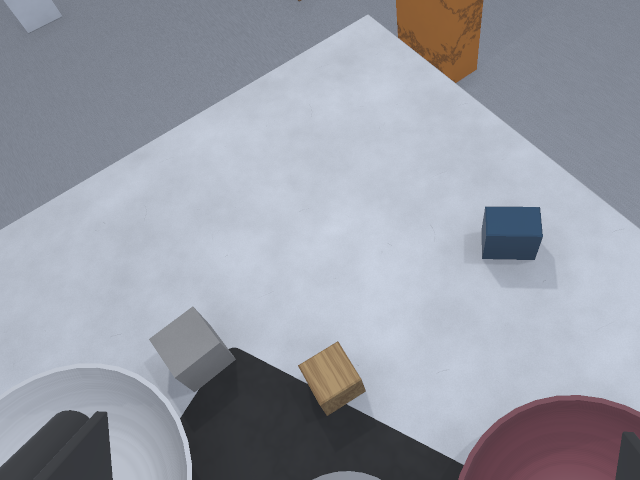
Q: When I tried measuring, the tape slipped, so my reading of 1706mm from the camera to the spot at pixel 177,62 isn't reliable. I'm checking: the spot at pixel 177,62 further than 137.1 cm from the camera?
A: yes
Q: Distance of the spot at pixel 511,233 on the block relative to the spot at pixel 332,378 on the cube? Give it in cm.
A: 15.8
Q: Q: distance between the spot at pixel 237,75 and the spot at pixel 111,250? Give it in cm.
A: 145.5
